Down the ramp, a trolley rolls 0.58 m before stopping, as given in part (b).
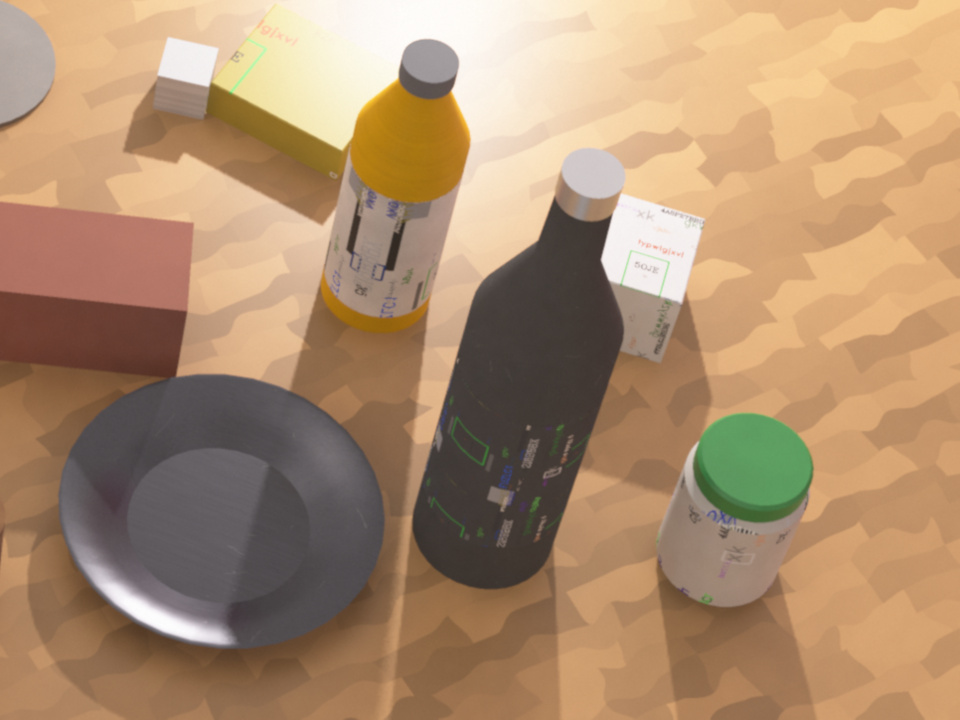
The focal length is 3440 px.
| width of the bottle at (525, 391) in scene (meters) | 0.07 |
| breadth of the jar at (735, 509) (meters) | 0.06 |
